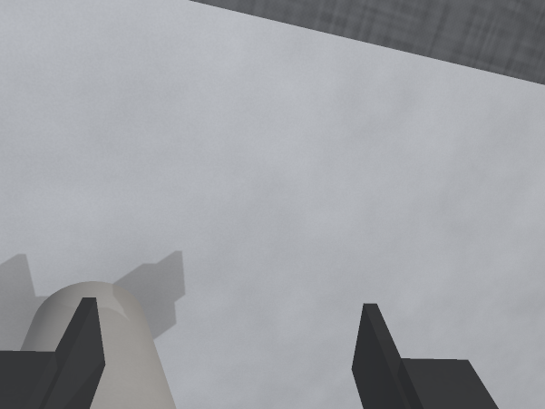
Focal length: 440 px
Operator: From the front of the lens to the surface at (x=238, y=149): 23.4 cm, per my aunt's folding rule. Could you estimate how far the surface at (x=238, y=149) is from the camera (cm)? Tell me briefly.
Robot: The z-distance from the camera to the surface at (x=238, y=149) is 23.4 cm.
